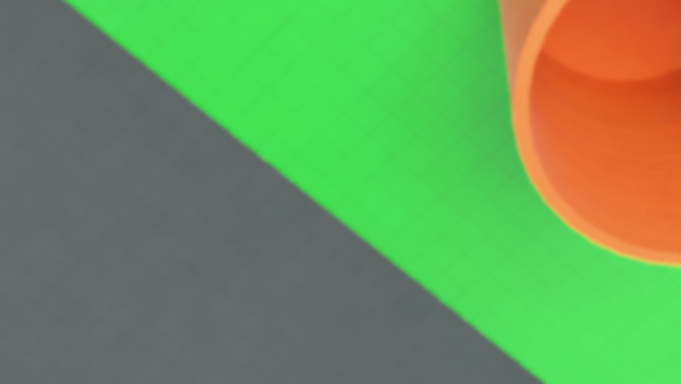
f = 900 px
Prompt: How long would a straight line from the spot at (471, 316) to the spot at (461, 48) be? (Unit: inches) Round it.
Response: ~4 in

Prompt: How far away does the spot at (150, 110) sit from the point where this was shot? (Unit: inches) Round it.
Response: ~42 in

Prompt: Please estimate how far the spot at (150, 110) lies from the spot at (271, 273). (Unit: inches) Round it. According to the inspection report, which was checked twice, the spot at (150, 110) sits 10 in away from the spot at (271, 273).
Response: 10 in

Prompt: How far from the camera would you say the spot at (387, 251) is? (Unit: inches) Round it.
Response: ~12 in

